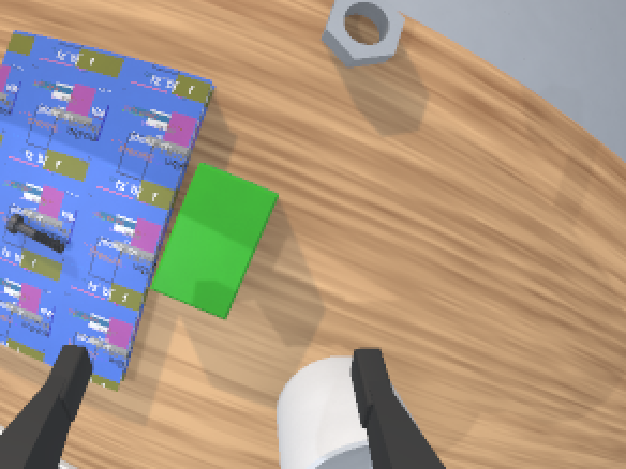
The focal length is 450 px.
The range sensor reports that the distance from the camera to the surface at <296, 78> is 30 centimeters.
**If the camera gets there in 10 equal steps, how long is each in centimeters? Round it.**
3 centimeters.

